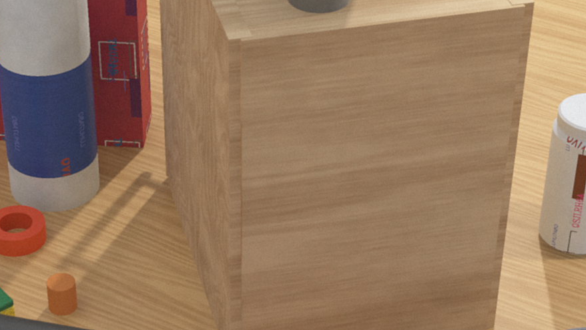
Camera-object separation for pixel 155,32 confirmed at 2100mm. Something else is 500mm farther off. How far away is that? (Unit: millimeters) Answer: That comes to 2600mm.
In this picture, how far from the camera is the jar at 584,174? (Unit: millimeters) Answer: That's 1651mm.
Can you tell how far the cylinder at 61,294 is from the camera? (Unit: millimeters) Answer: 1603mm from the camera.
